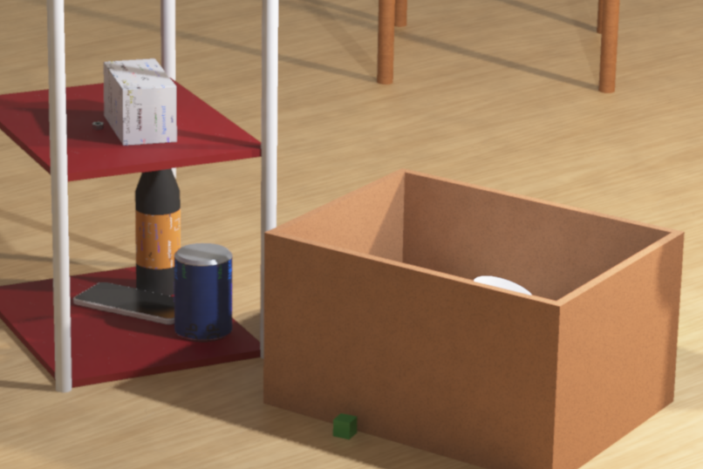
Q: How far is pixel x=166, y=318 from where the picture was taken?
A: 3.28m
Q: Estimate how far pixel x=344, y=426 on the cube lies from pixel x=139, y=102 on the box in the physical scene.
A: 0.48m
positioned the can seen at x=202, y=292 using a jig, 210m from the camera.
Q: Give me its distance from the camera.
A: It looks closer to 3.2m, so I'd double-check that 210m.
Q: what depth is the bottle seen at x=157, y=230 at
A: 3.34m
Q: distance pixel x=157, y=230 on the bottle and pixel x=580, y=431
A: 0.72m
